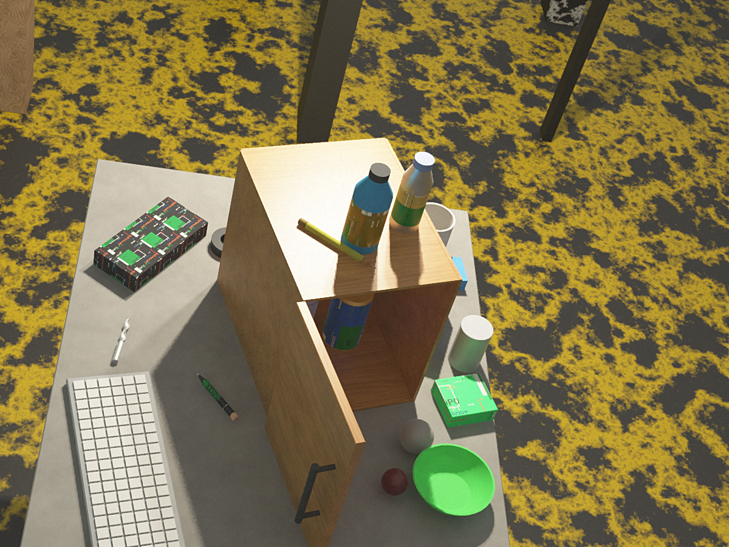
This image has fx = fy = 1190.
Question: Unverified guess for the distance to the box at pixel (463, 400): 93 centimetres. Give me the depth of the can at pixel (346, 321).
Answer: It's about 196 centimetres away.

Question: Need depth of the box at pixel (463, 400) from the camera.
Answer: The camera is 197 centimetres from the box at pixel (463, 400).

